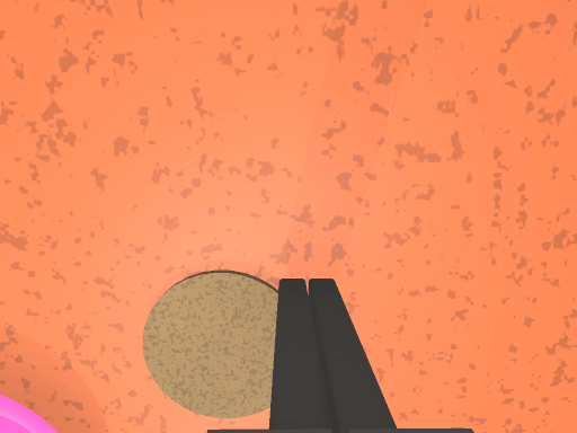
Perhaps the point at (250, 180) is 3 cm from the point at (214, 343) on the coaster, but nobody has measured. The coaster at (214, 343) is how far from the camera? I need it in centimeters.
15.3 centimeters.

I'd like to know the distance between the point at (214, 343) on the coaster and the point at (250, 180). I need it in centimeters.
9.1 centimeters.

